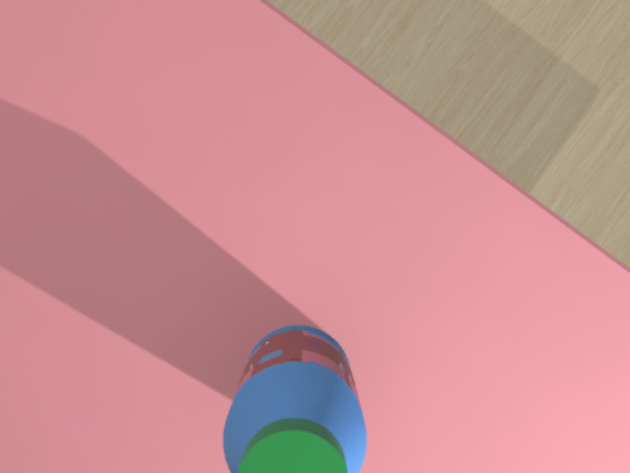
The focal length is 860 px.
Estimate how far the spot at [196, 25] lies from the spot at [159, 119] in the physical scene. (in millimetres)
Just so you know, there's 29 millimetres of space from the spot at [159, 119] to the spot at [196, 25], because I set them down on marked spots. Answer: 29mm
